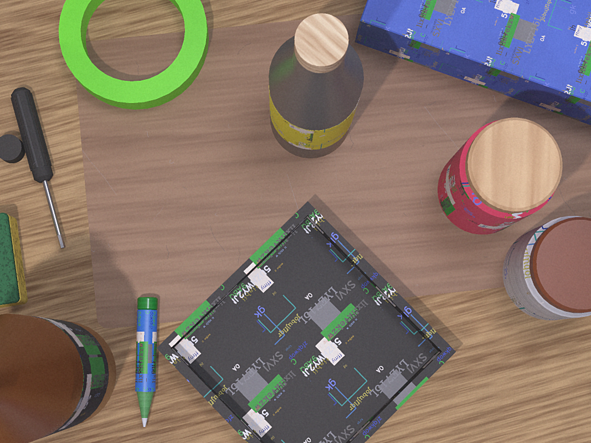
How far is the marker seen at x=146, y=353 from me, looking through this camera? about 873 mm
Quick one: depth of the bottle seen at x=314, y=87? about 728 mm
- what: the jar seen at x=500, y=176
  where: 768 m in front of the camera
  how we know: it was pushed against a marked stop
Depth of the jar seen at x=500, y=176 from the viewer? About 768 mm, going by the photo. Is 768 m a typo?
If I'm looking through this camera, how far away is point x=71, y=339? about 743 mm
